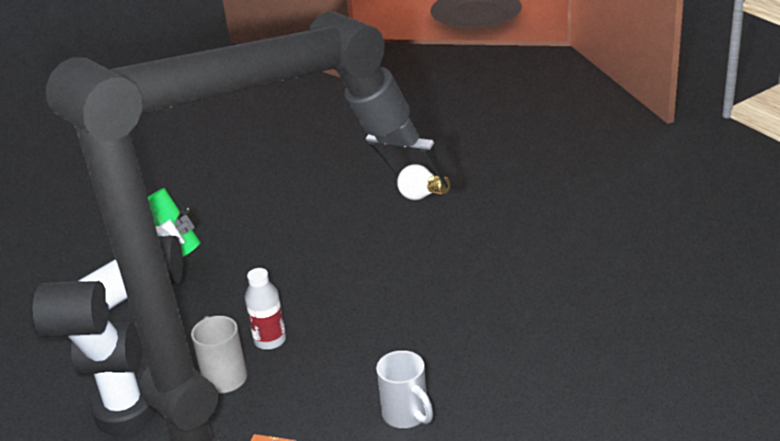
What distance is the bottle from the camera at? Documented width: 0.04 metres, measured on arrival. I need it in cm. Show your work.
Real size ≈ 4.0 cm (your figure)
Edge pixels: (247, 312), (280, 305)
Apparent size = √((280 − 247)² + (312 − 305)²) = 34 px
Focal length ≈ 1100 px
Depth = focal length × real size ÷ apparent size = 1100 × 4.0 ÷ 34 = 129.4 cm
